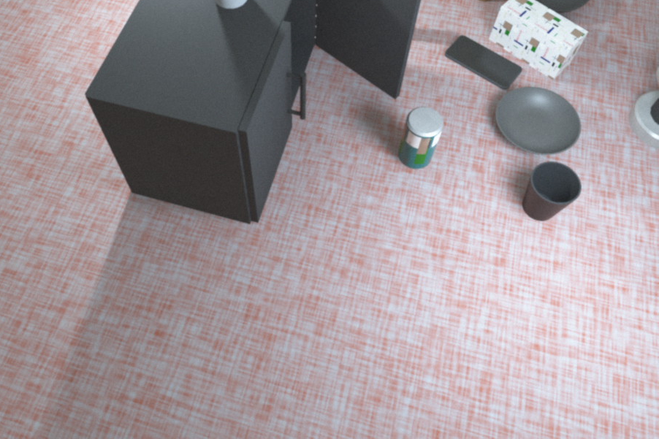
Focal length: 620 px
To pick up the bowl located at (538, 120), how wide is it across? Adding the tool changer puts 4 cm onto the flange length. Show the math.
Depth ≈ 123.3 cm
Opposite edges: (497, 120), (579, 120)
Size in pixels = 579 - 497 = 82 px
Actual size = depth * size in pixels / focal length = 123.3 * 82 / 620 = 16.3 cm
